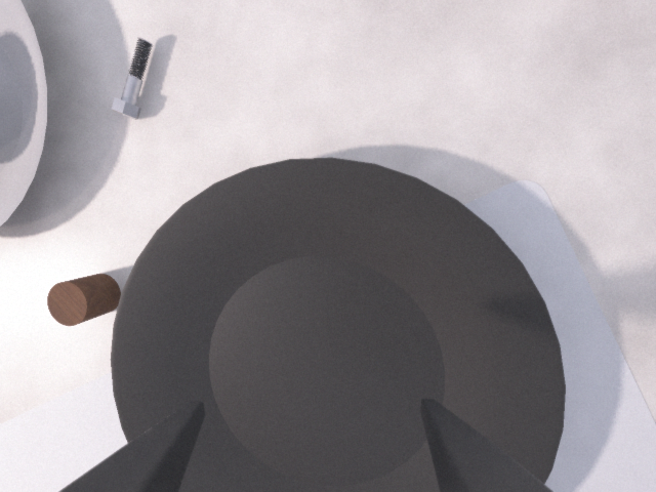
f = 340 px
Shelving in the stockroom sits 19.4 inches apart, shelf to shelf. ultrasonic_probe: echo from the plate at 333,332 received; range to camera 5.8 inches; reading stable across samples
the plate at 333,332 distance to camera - 5.8 inches
